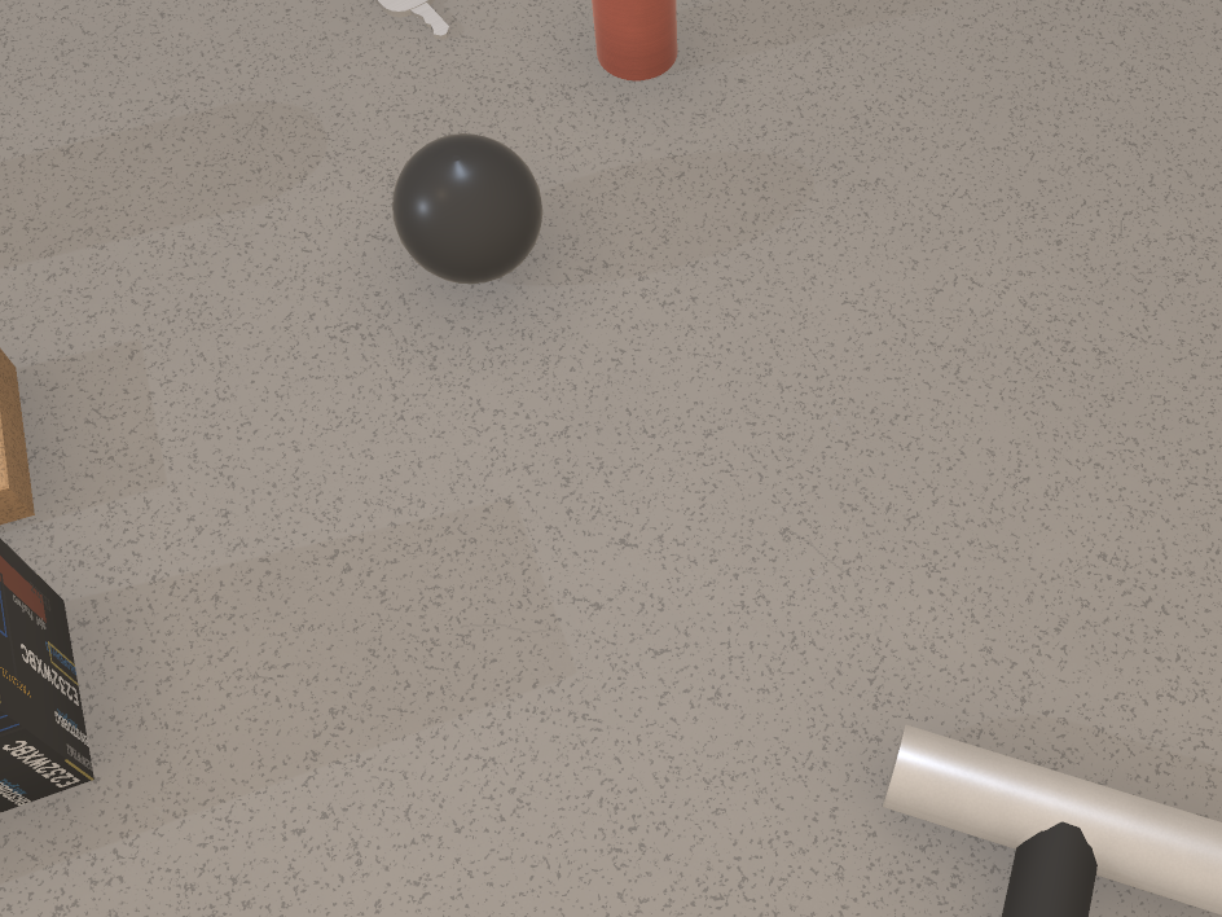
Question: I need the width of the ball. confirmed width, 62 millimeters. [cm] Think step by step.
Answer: Actual span = 6.2 cm (your figure)
Answer: 6.2 cm
